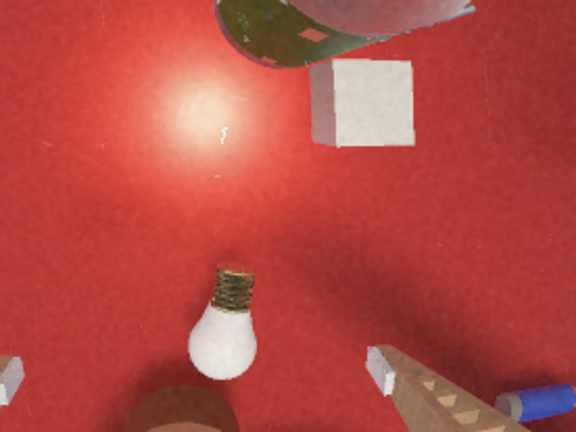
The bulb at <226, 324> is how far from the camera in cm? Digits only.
19.2
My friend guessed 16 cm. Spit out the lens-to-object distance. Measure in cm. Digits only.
19.2
